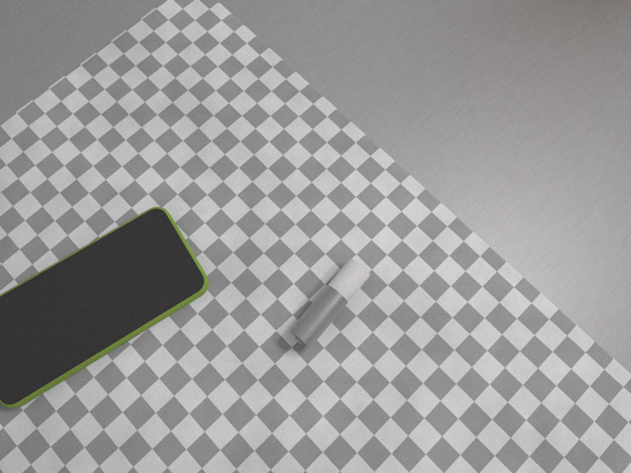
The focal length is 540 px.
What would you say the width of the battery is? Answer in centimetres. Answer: Close to 1.7 centimeters.
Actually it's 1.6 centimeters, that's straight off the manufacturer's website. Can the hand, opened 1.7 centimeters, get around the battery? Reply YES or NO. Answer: YES
